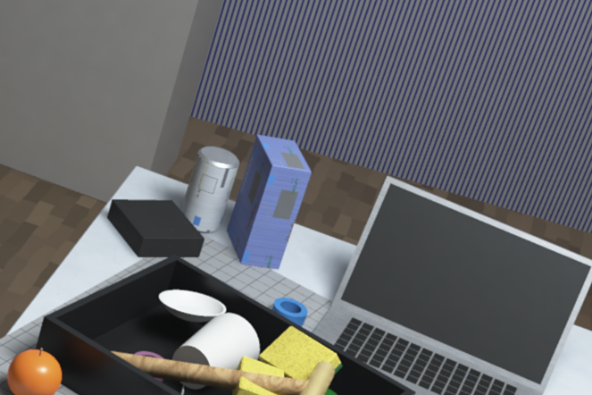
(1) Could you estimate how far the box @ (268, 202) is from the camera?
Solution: 8ft
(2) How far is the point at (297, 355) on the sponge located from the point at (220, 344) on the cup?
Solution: 0.3ft
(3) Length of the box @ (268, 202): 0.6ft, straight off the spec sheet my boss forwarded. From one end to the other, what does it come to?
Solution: 0.6ft
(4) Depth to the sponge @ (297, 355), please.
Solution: 6.3ft
